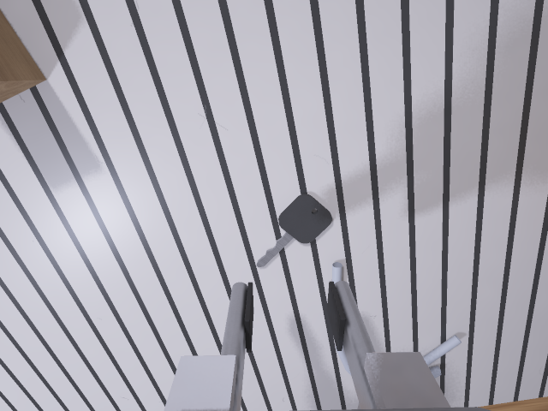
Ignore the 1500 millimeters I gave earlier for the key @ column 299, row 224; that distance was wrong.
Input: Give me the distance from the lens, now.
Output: roughly 188 millimeters
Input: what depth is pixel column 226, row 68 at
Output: roughly 154 millimeters
